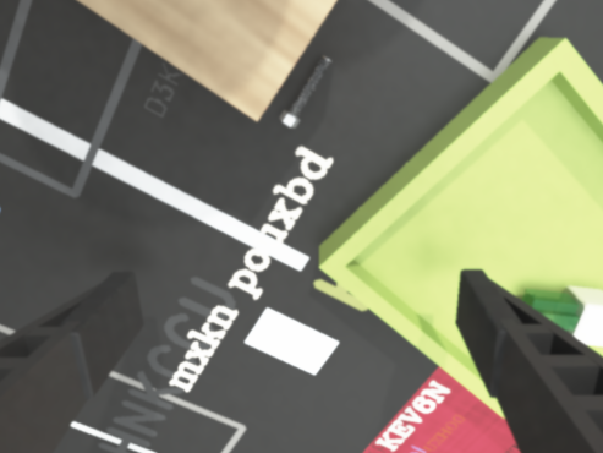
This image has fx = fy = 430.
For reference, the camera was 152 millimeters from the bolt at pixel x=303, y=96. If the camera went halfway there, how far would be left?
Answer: Going by the figure you gave, it's 76 millimeters.
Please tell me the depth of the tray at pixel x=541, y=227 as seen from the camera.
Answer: Depth: 171 millimeters.
